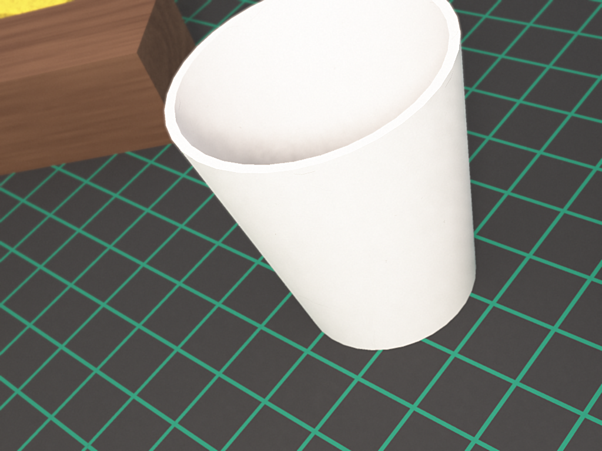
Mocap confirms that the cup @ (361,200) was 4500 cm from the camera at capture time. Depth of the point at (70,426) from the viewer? ~33.1 cm.
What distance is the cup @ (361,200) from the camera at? Roughly 24.8 cm. The 4500 cm figure must have the wrong number or unit.
